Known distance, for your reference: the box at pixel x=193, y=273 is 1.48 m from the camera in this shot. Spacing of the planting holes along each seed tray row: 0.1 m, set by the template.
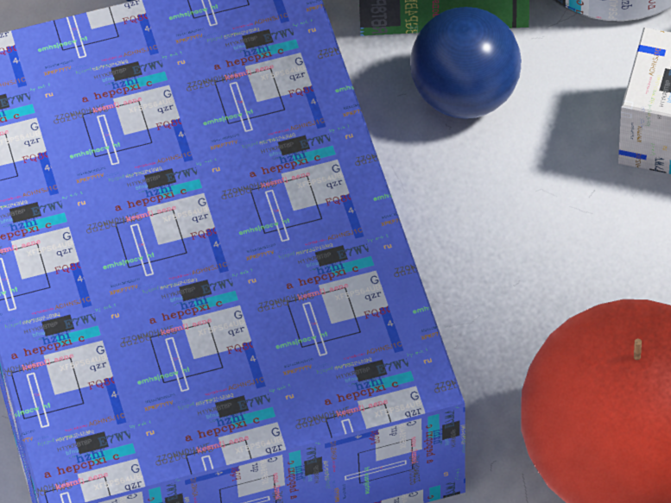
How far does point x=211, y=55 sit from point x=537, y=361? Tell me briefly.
It comes to 0.19 m.
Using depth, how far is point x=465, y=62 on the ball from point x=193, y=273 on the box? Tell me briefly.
0.16 m
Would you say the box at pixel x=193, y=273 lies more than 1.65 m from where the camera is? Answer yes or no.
No.
